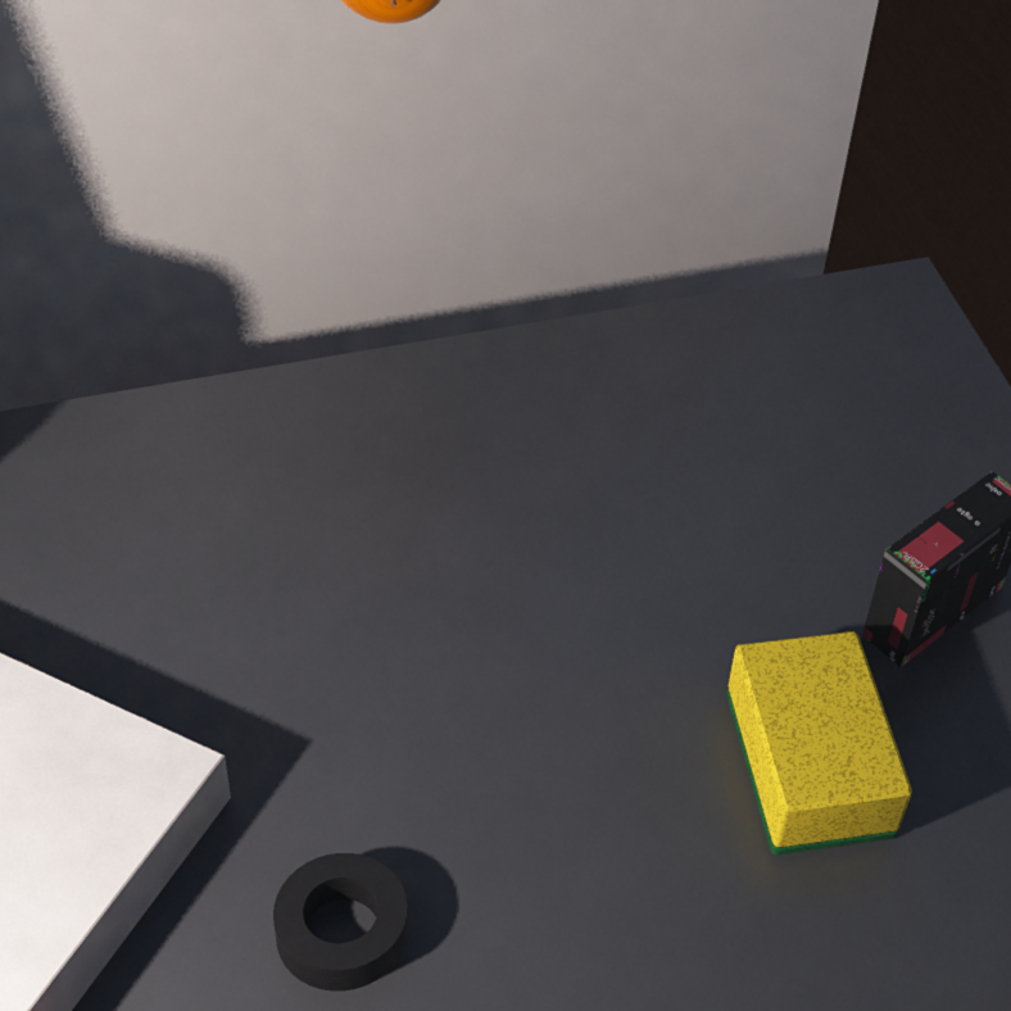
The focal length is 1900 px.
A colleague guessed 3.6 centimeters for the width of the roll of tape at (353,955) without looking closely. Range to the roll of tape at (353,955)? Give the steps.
True size: about 5.7 cm
Edges: (273, 922), (407, 922)
Size in pixels = 407 - 273 = 134 px
Distance = focal length * true size / size in pixels = 1900 * 5.7 / 134 = 80.8 cm
